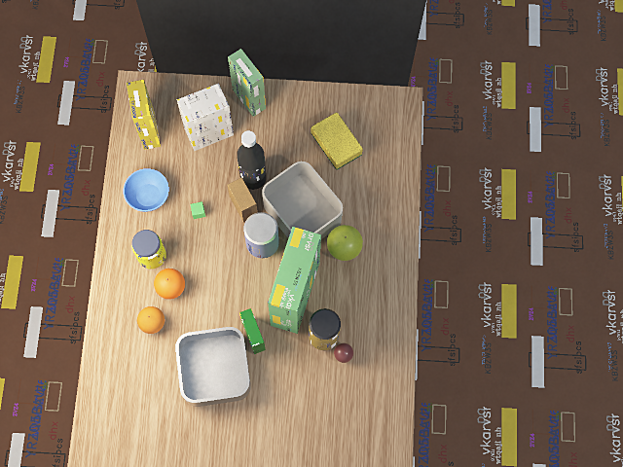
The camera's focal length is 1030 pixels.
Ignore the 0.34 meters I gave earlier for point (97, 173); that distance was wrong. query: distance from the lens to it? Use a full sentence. The z-distance from the camera to point (97, 173) is 3.12 meters.
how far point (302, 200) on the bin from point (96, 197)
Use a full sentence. Measured in 3D, the distance from point (302, 200) on the bin to point (96, 197) is 0.97 meters.
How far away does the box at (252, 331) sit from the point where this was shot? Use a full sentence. The camera is separated from the box at (252, 331) by 2.18 meters.
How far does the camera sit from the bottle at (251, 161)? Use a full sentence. In camera coordinates, the bottle at (251, 161) has a depth of 2.22 meters.
